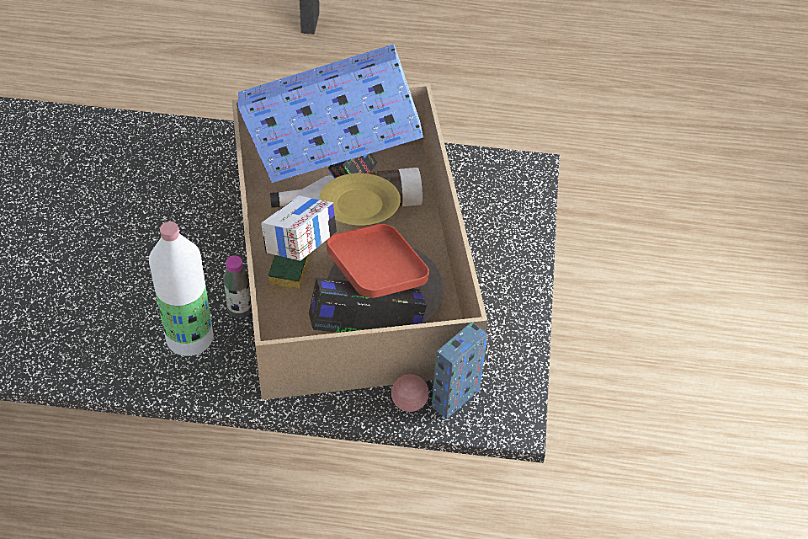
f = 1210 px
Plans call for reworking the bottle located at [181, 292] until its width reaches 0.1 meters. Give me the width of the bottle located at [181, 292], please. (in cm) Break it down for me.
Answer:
Distance ≈ 209.0 cm
Edge pixels: (156, 293), (204, 283)
Span in pixels = √((204 - 156)² + (293 - 283)²) = 49 px
Actual span = distance × span in pixels / focal length = 209.0 × 49 / 1210 = 8.5 cm
